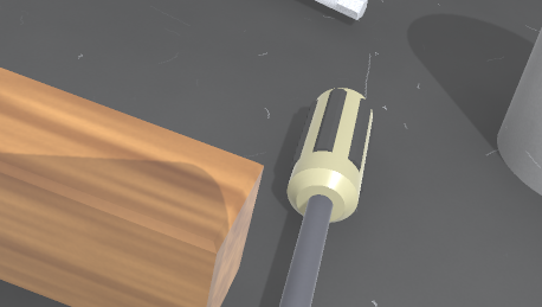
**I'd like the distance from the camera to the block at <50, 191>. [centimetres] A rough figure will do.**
9 centimetres.

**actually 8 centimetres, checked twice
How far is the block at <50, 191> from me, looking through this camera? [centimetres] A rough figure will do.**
8 centimetres.

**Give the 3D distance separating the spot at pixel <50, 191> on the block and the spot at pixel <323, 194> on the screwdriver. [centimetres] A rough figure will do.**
6 centimetres.

